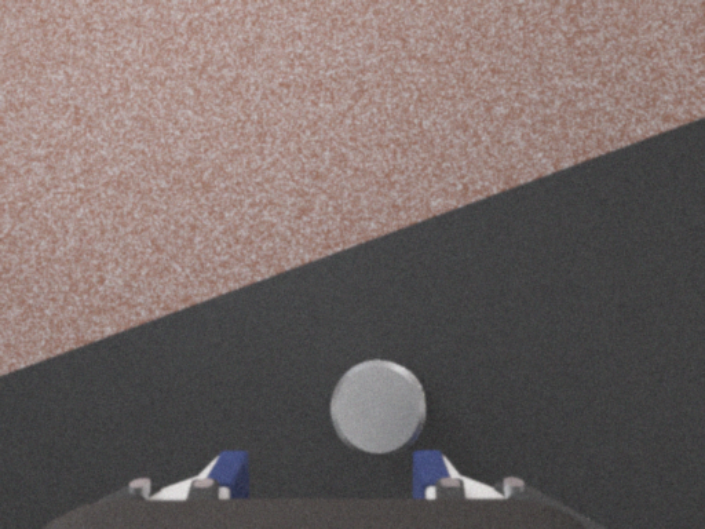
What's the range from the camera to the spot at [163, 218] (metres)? 1.465 m.
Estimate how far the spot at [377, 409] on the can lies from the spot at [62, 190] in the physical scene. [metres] 1.475 m.
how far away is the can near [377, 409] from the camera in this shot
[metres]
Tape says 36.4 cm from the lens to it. 0.364 m.
